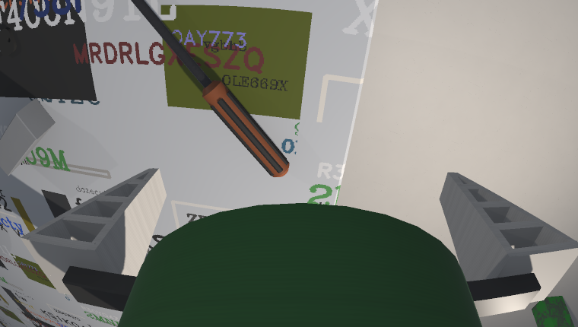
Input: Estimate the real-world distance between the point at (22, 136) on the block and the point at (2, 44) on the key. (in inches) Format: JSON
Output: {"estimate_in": 2.9}
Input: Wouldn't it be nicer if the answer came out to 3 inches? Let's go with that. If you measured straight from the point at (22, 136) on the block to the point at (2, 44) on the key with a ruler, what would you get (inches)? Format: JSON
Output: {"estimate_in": 2.9}
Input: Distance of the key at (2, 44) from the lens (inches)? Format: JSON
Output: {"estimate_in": 6.8}
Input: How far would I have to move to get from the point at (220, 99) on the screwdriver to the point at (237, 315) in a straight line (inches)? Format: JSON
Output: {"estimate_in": 6.2}
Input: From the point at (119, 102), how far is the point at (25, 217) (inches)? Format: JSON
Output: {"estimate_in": 9.3}
